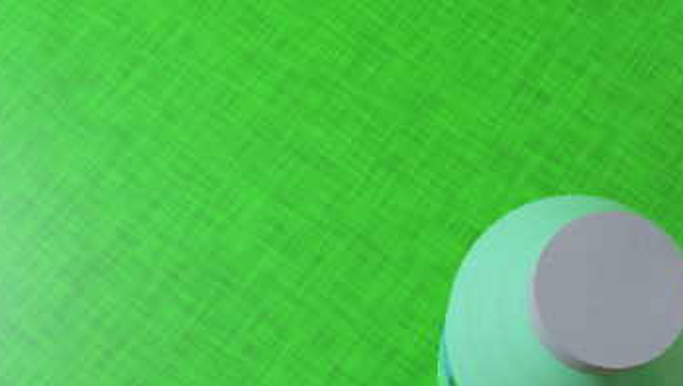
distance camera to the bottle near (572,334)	0.191 m.
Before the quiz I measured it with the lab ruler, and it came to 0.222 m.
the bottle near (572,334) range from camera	0.222 m.
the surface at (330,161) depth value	0.395 m.
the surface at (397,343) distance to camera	0.375 m.
